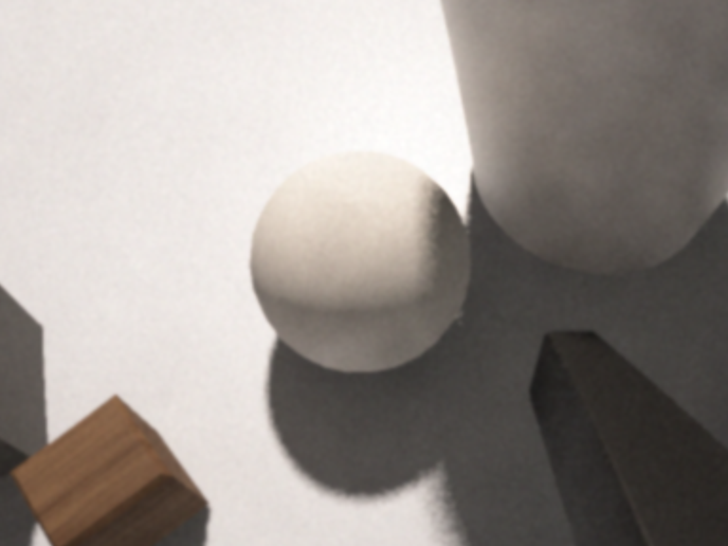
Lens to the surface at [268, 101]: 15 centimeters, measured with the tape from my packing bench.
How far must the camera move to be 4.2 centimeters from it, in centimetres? 10.8 centimeters
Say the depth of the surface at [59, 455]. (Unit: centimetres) approximately 9.4 centimeters
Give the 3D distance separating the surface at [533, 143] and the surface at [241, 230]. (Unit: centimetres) approximately 6.1 centimeters
